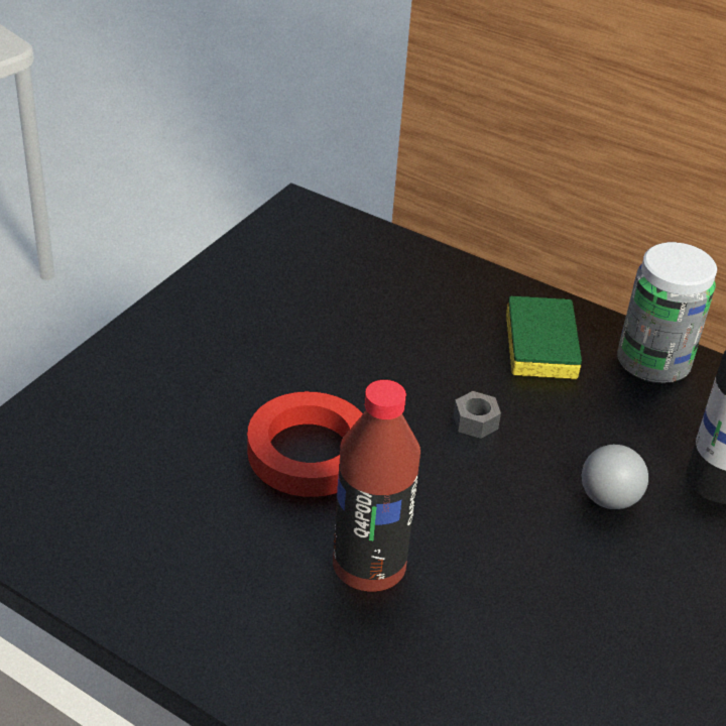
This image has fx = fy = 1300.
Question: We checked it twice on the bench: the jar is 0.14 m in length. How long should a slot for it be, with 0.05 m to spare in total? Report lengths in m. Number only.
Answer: 0.19

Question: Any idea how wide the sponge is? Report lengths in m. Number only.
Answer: 0.07

